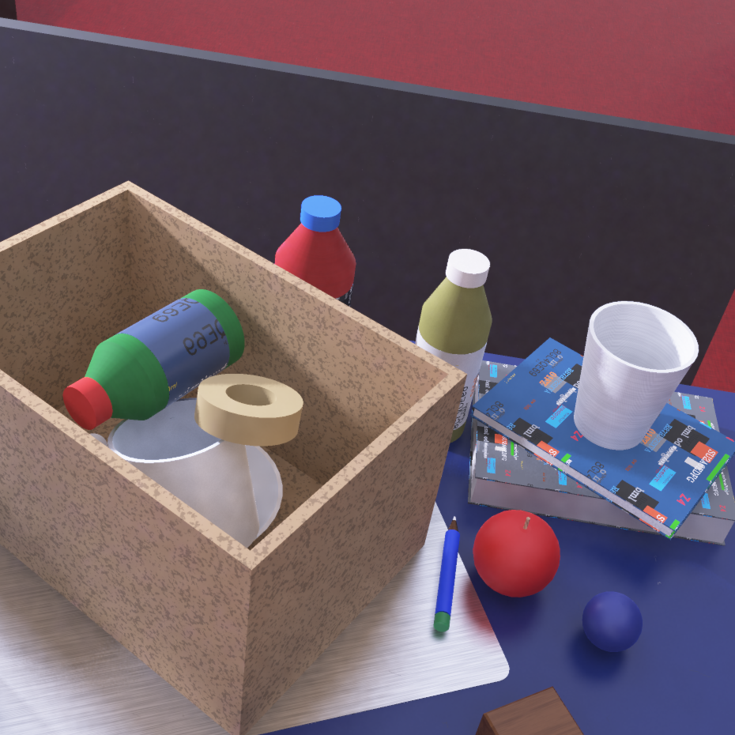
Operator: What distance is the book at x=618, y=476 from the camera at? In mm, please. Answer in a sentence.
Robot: In camera coordinates, the book at x=618, y=476 has a depth of 761 mm.
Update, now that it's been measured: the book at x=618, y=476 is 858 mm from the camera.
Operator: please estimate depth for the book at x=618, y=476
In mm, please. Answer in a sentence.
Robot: Relative to the camera, the book at x=618, y=476 sits at a depth of 858 mm.
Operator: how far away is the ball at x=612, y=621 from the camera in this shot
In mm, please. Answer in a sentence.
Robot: The ball at x=612, y=621 sits 755 mm from the camera.
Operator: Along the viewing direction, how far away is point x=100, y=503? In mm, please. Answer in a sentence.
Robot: The depth at point x=100, y=503 is 641 mm.
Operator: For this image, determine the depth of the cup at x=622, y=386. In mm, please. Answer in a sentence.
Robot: In camera coordinates, the cup at x=622, y=386 has a depth of 823 mm.
